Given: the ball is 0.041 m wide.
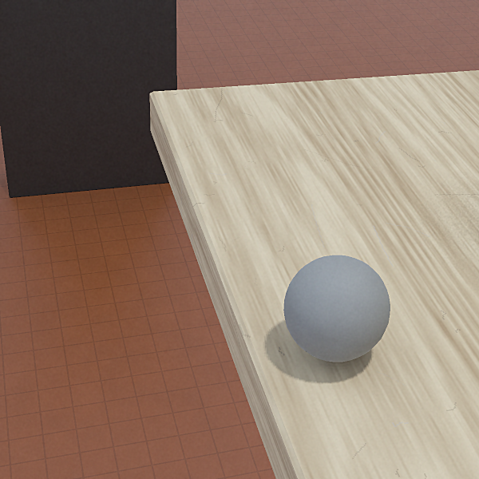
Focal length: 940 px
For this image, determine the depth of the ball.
about 0.356 m
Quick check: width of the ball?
0.041 m
